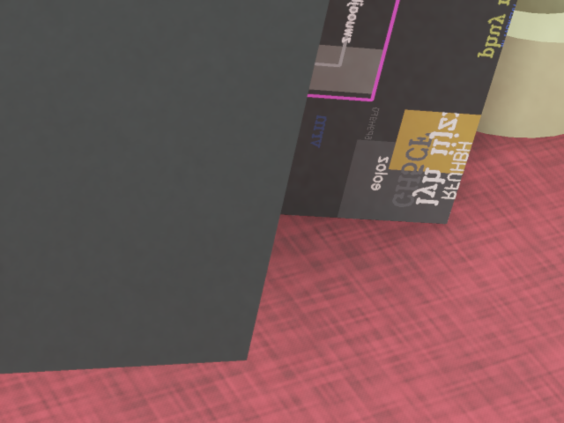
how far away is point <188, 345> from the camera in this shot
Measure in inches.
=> 17.5in
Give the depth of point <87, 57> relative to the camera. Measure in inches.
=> 14.7in
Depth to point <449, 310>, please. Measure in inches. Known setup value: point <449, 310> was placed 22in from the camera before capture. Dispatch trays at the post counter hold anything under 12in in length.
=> 22in
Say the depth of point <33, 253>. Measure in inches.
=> 14.9in
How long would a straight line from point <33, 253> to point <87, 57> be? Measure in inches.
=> 2.2in
